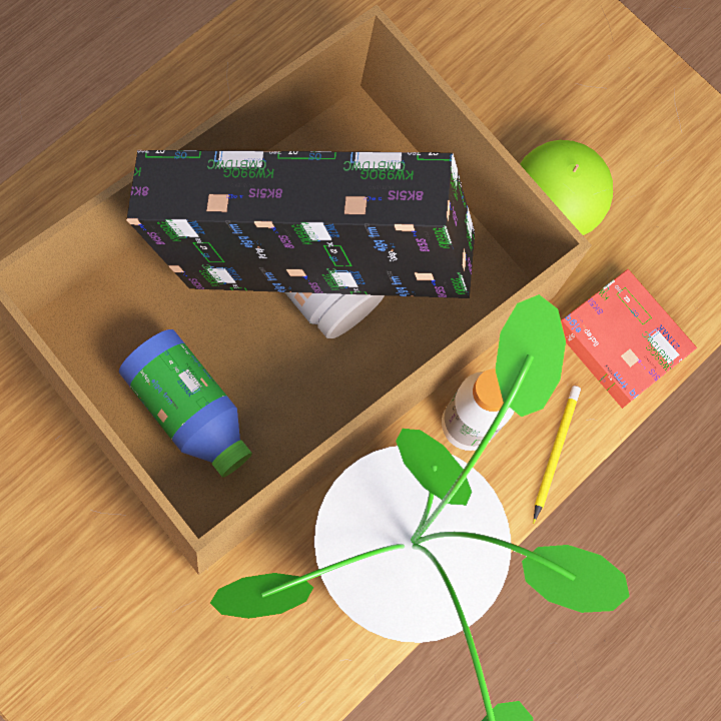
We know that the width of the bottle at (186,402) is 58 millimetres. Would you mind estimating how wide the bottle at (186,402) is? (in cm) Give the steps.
True size ~ 5.8 cm (from the question)
So the width is 5.8 cm.
